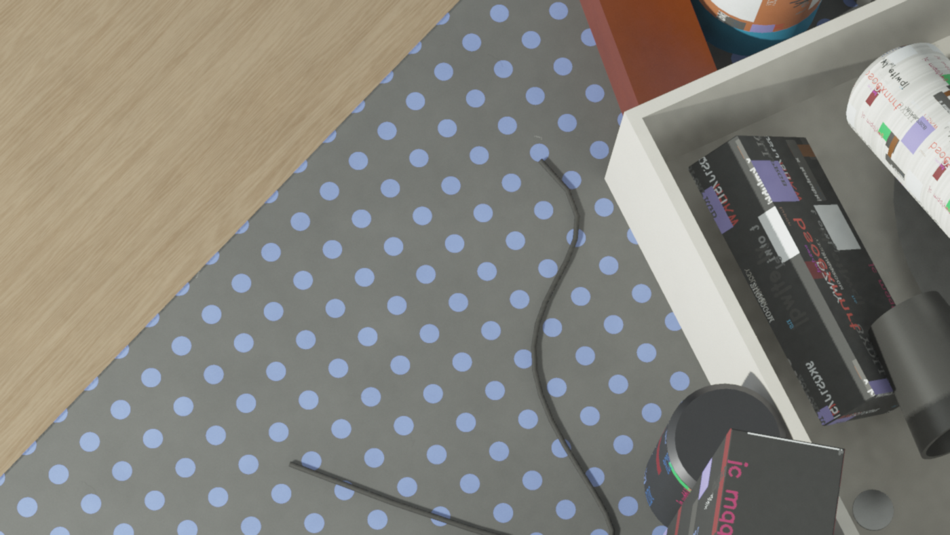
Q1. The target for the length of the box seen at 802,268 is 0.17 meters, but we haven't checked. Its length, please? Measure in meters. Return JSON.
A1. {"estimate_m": 0.18}

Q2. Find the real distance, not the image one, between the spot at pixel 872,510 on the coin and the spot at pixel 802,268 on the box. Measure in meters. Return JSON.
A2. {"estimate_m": 0.16}

